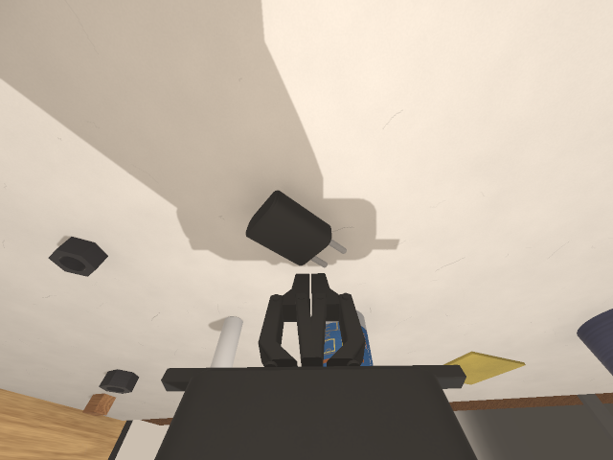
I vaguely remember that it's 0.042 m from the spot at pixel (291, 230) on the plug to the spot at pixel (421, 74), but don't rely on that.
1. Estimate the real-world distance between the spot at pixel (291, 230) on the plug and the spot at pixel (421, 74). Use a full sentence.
A string stretched from the spot at pixel (291, 230) on the plug to the spot at pixel (421, 74) would measure 0.095 m.
